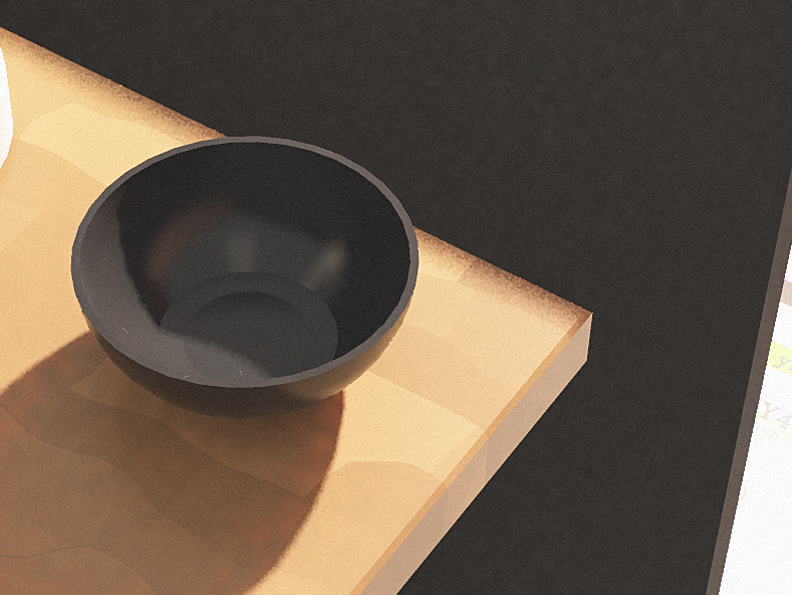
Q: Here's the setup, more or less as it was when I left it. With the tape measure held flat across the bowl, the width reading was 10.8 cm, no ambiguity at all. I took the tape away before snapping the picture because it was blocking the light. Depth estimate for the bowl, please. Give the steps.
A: True size = 10.8 cm (as stated)
Edges: (72, 277), (416, 277)
Size in pixels = 416 - 72 = 344 px
Focal length ≈ 2300 px
Depth = focal length · true size / size in pixels = 2300 · 10.8 / 344 = 72.2 cm
